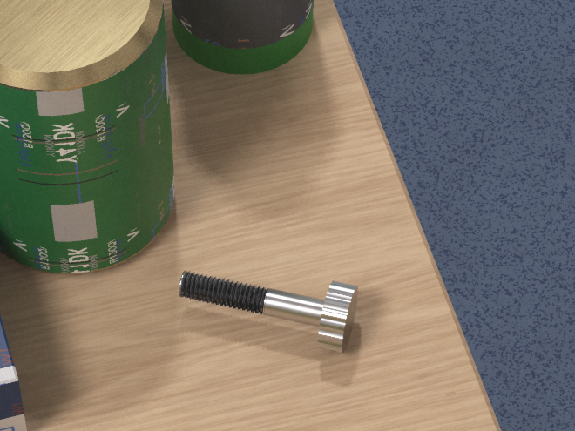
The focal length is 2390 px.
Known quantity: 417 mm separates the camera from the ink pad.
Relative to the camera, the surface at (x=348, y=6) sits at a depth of 1959 mm.
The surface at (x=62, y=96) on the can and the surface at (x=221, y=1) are 125 mm apart.
